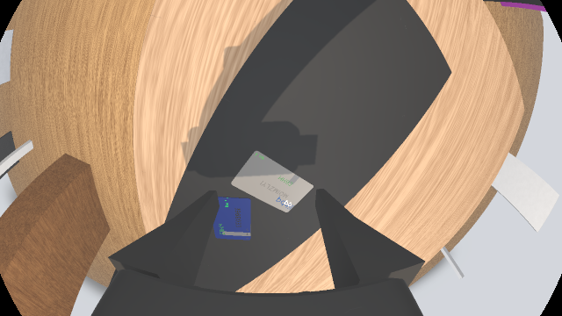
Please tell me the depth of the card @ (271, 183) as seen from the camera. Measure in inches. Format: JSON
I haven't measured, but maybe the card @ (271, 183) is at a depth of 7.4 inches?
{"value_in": 8.6}

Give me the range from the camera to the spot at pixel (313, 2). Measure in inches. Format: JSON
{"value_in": 5.1}

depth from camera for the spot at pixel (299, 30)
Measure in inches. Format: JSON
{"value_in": 5.6}

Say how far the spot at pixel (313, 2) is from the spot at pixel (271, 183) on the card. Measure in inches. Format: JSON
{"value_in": 7.8}

